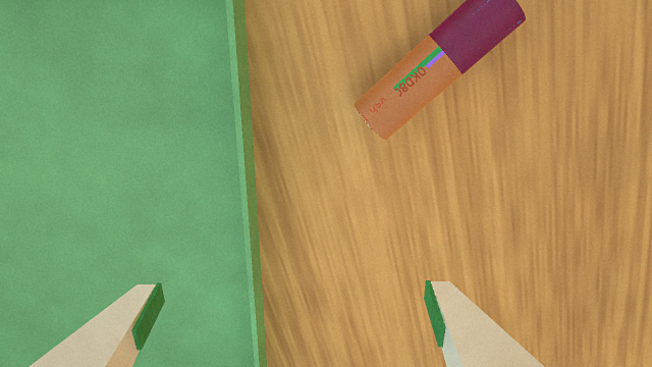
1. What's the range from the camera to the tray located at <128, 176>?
Along the camera's viewing axis, the tray located at <128, 176> is 21.3 cm out.
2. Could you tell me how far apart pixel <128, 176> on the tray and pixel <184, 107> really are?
The 3D distance between pixel <128, 176> on the tray and pixel <184, 107> comes to 4.7 cm.
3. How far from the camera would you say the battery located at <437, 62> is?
The depth of the battery located at <437, 62> is 17 cm.
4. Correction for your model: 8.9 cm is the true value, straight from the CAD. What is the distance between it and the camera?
Seen from the camera, the battery located at <437, 62> lies at a depth of 8.9 cm.
